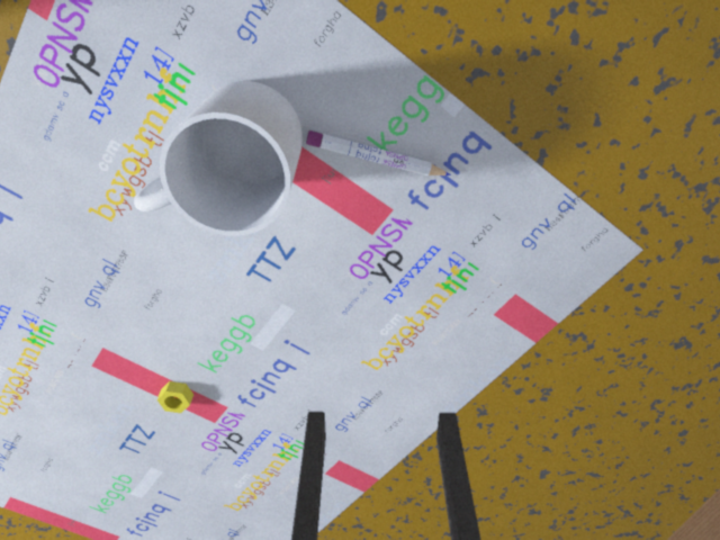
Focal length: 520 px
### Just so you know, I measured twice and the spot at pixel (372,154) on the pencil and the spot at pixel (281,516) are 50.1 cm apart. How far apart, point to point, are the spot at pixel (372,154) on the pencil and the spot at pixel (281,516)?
50.1 cm

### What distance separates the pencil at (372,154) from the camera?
~41.8 cm

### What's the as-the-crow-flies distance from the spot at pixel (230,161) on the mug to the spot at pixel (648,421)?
~53.6 cm

